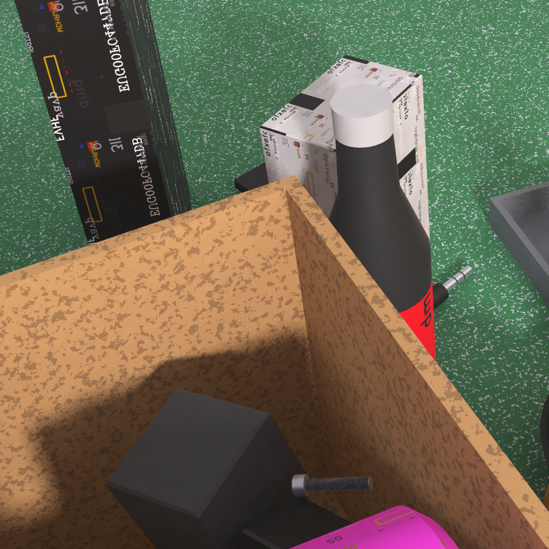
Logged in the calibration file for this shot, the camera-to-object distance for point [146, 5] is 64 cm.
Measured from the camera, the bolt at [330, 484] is 39 cm away.
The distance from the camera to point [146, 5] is 64 cm.
